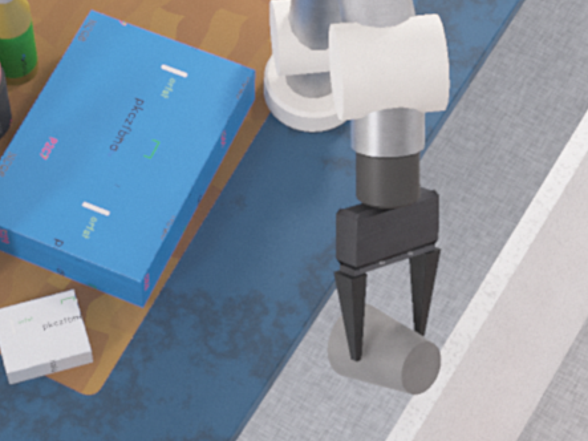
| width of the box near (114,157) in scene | 0.21 meters. |
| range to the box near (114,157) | 1.99 meters. |
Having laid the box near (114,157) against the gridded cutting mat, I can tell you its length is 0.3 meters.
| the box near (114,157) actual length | 0.3 meters. |
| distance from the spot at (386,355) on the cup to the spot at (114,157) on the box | 0.48 meters. |
